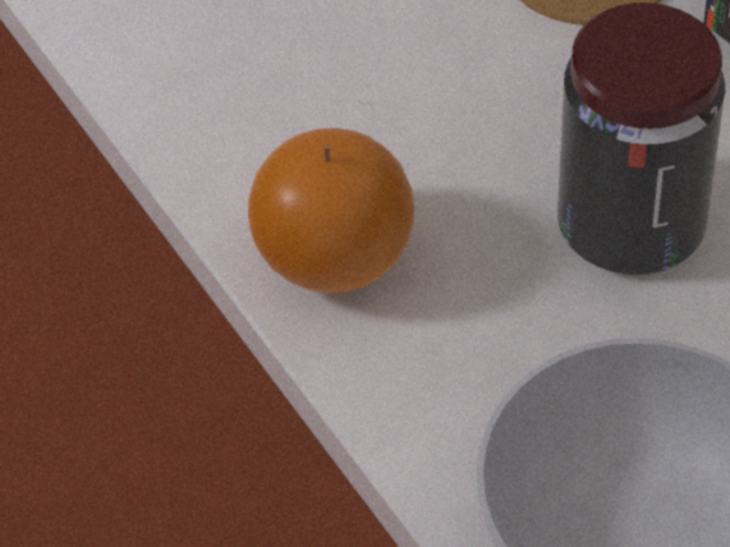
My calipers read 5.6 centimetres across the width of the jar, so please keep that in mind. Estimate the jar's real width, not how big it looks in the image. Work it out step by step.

Real size = 5.6 cm (as stated)
No estimate is needed, so the answer is 5.6 cm.
